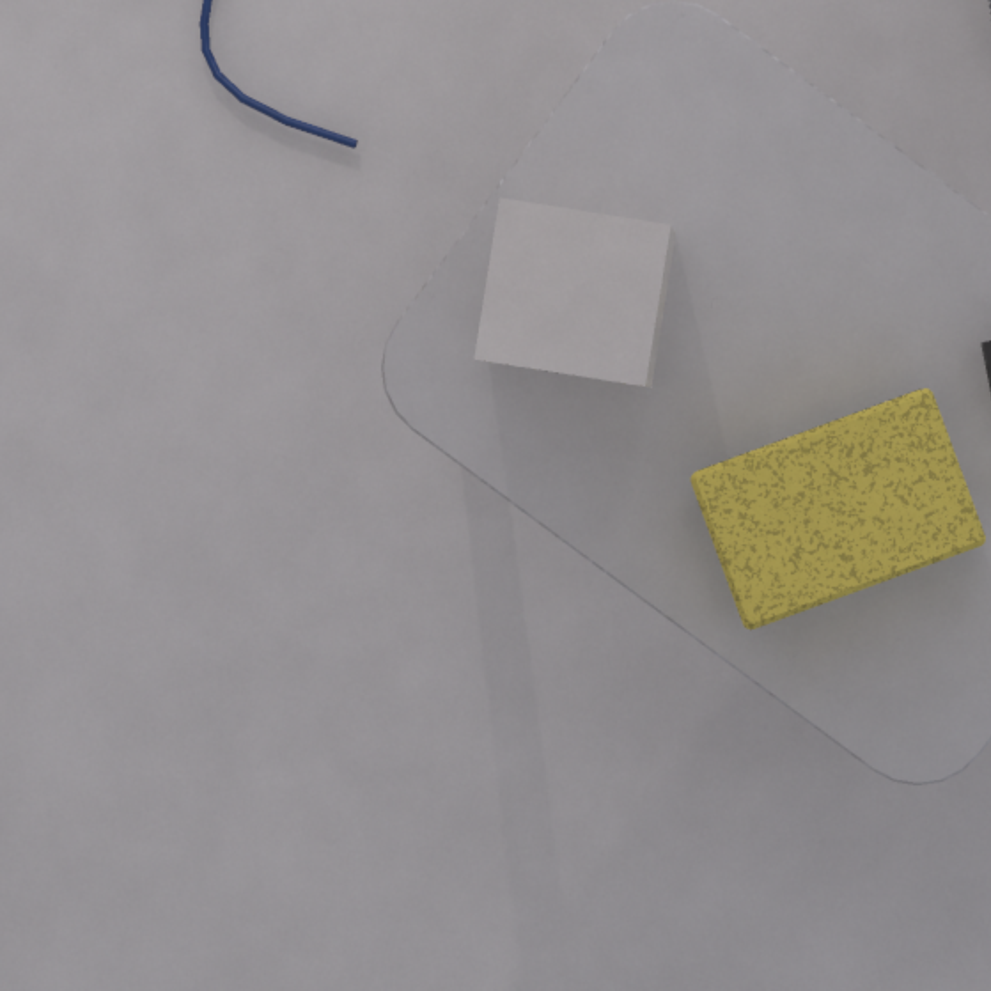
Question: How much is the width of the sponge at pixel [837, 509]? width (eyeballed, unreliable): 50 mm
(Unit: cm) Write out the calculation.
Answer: Depth ≈ 103.6 cm
Edges: (809, 429), (866, 586)
Size in pixels = √((866 − 809)² + (586 − 429)²) = 167 px
Focal length ≈ 3110 px
Physical size = depth × size in pixels / focal length = 103.6 × 167 / 3110 = 5.6 cm
